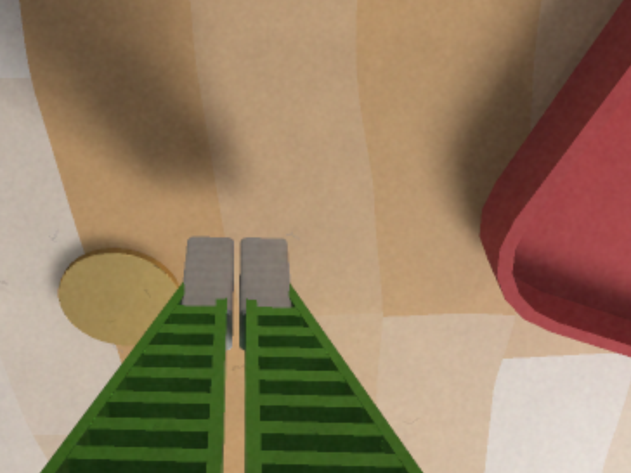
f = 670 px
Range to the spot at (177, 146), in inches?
4.7
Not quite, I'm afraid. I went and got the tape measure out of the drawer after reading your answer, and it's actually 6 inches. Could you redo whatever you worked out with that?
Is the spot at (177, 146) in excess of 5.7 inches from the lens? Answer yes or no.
yes
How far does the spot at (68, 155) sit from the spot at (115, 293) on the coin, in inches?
1.6
